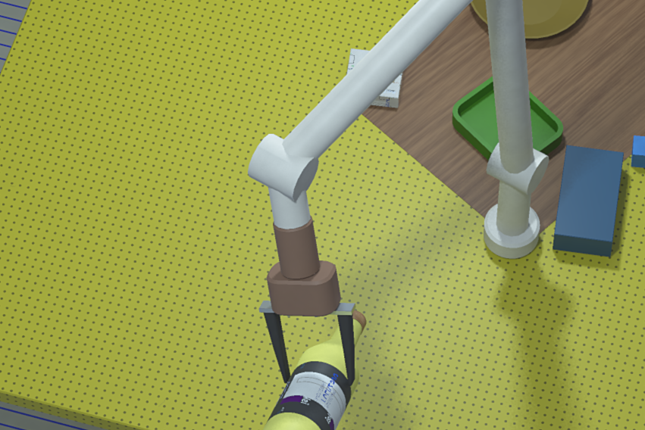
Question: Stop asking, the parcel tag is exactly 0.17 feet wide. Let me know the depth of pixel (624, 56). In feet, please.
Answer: 15.5 feet

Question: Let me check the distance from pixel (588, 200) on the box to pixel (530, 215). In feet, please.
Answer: 0.3 feet

